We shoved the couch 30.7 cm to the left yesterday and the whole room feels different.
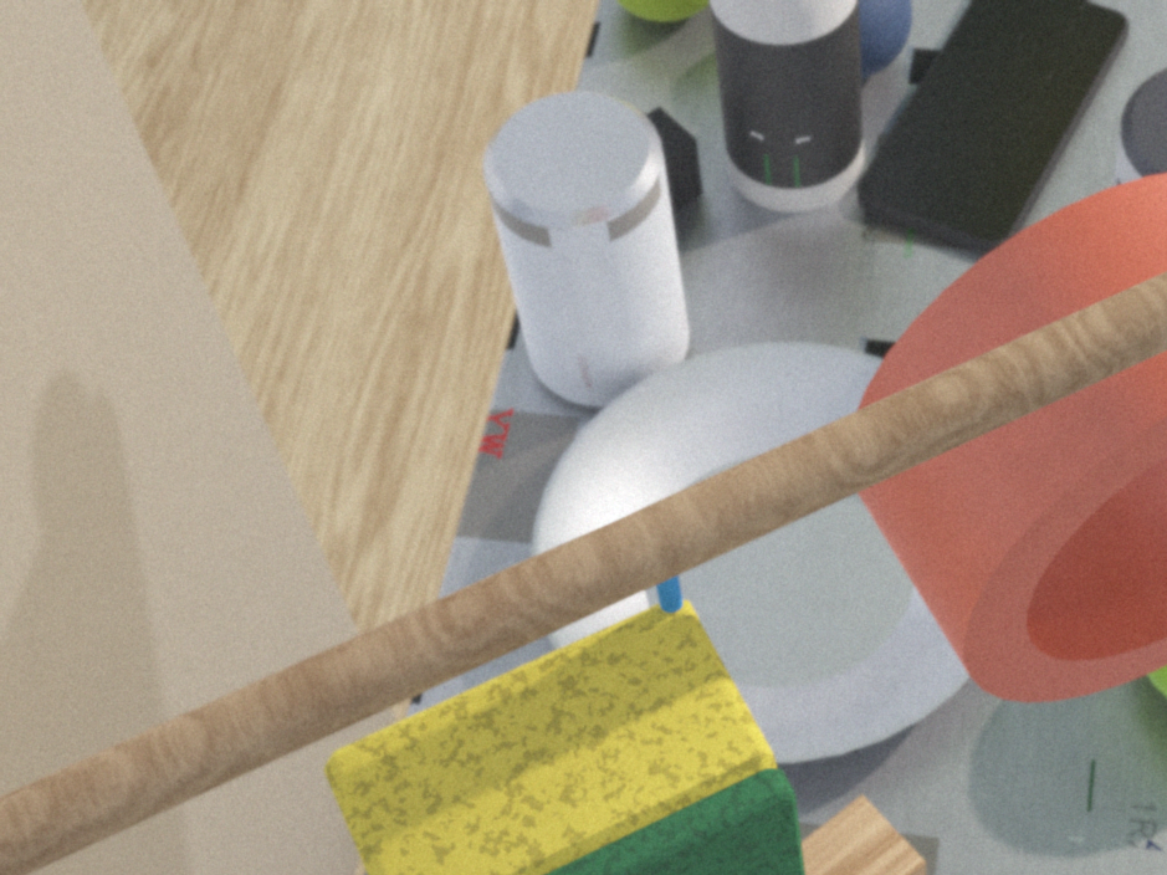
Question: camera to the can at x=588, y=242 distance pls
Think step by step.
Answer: Actual size ≈ 6.4 cm
Edge pixels: (507, 268), (672, 227)
Apparent size = √((672 - 507)² + (268 - 227)²) = 170 px
Focal length ≈ 2210 px
Depth = focal length × actual size / apparent size = 2210 × 6.4 / 170 = 83.2 cm
